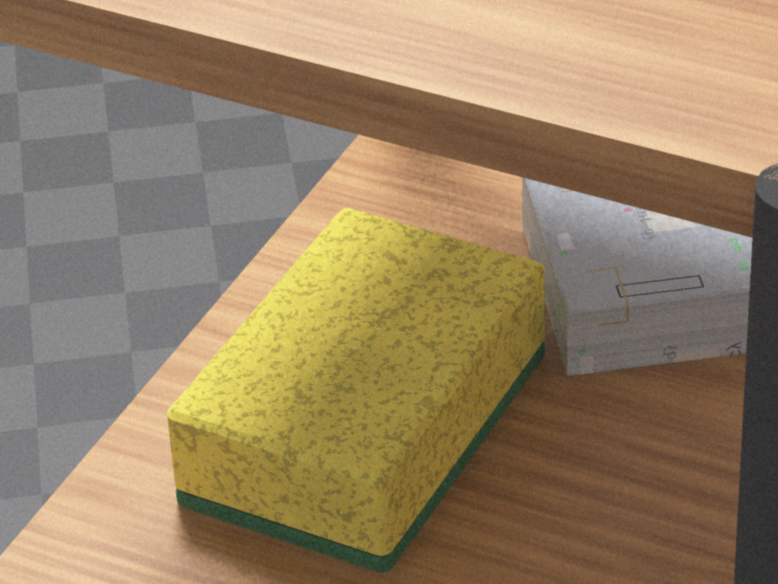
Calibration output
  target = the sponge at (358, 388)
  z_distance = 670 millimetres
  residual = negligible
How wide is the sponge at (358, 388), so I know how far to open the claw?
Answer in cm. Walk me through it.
Distance = 67.0 cm (from the question)
Endpoints: (255, 309), (468, 461)
Size in pixels = √((468 - 255)² + (461 - 309)²) = 262 px
Focal length ≈ 2770 px
True size = distance × size in pixels / focal length = 67.0 × 262 / 2770 = 6.3 cm
